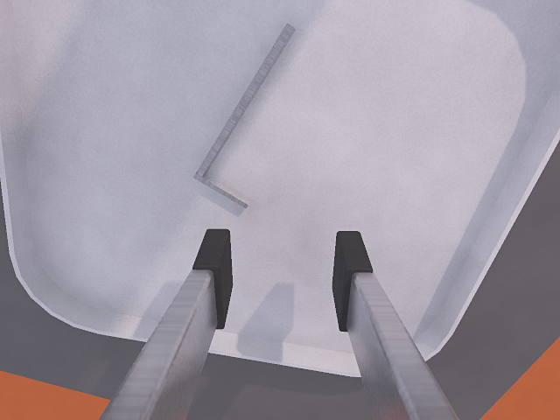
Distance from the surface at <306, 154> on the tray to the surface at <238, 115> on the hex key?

1.1 inches

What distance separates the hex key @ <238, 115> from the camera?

5.4 inches

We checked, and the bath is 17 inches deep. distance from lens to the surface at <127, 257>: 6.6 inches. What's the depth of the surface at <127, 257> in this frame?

6.6 inches

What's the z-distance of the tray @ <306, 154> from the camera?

5.7 inches

